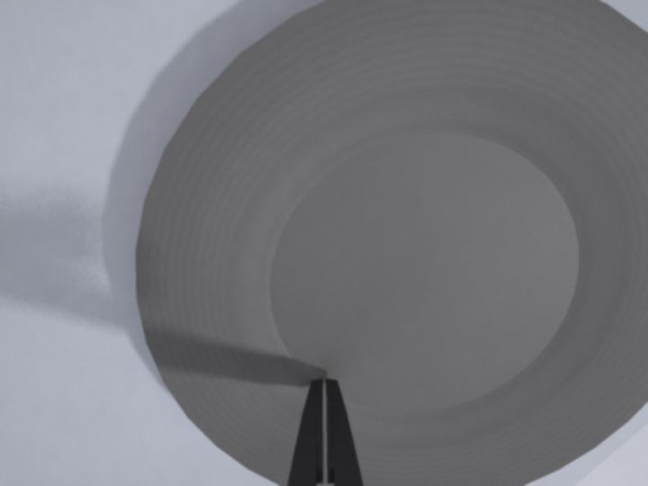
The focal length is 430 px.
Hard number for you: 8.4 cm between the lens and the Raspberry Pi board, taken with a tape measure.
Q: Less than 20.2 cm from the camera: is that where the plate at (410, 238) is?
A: yes
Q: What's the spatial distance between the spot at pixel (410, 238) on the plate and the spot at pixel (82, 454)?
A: 16.3 cm
